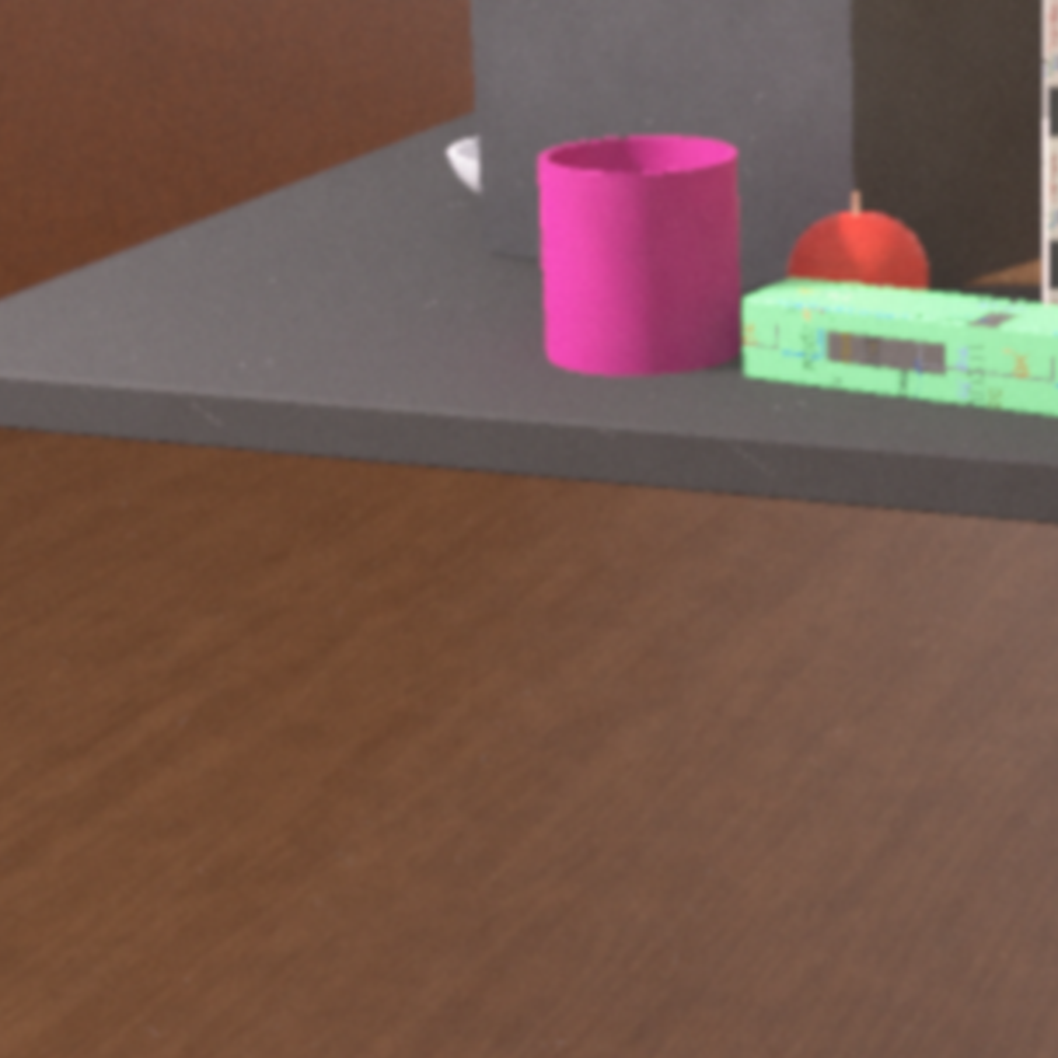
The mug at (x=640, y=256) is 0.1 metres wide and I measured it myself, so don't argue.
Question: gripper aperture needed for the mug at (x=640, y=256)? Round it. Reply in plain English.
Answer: 0.1 metres

